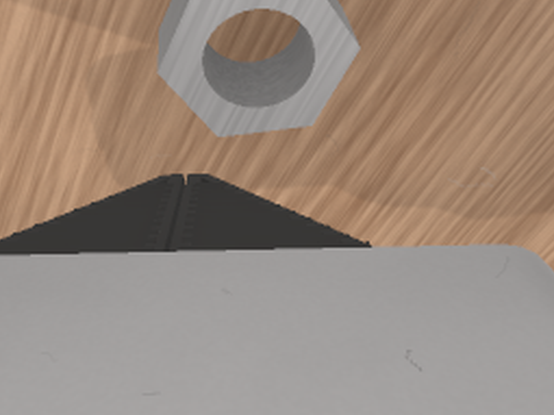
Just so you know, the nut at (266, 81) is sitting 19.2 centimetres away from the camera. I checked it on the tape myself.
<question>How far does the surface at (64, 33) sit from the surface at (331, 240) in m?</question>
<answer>Approximately 0.107 m</answer>
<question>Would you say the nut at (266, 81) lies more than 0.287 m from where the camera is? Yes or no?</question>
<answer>No</answer>
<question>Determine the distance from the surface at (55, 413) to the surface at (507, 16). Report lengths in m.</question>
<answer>Approximately 0.174 m</answer>
